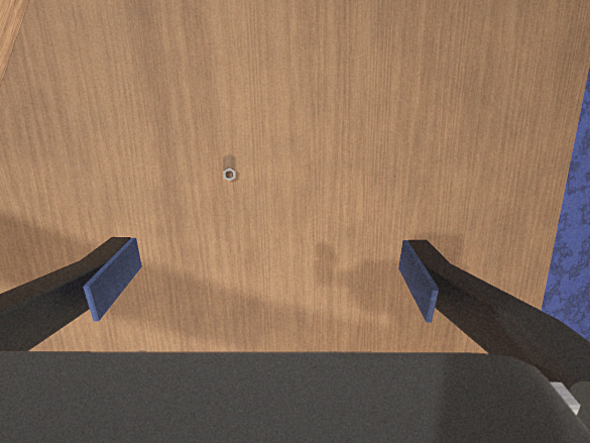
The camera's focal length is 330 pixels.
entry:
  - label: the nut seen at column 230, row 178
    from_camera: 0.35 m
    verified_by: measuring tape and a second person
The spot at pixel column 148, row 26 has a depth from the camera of 0.295 m.
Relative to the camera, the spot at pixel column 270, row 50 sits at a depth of 0.329 m.
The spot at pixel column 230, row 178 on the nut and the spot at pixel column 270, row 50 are 0.138 m apart.
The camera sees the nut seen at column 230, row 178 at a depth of 0.35 m.
